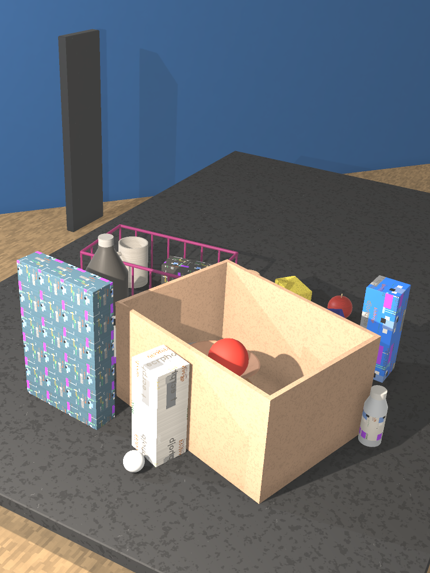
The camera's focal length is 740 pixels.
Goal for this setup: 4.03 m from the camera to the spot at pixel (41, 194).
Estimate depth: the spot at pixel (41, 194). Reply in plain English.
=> The spot at pixel (41, 194) has a depth from the camera of 4.05 m.
